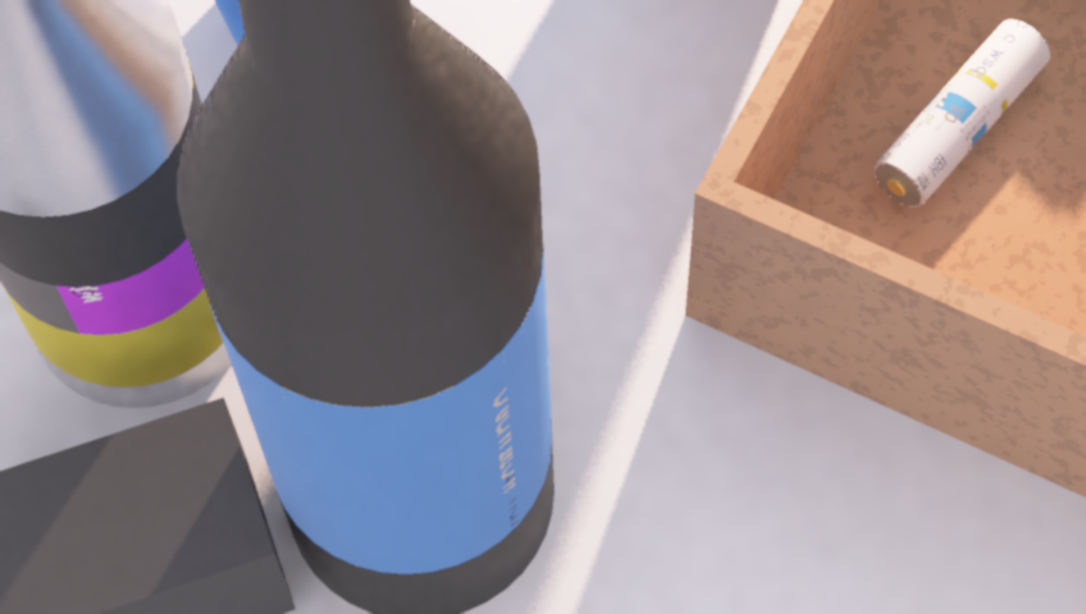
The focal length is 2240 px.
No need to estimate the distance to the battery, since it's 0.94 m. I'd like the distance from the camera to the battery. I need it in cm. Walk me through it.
Distance ≈ 94.0 cm (your figure)
There's nothing to calculate: the depth is 94.0 cm.
